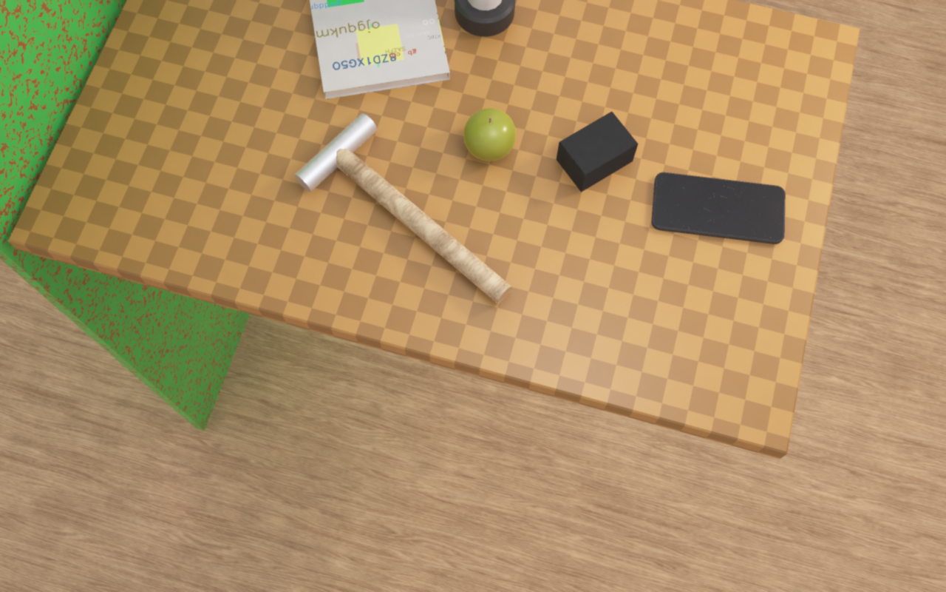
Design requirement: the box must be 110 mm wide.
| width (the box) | 84 mm. |
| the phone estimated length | 151 mm. |
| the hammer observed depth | 1113 mm. |
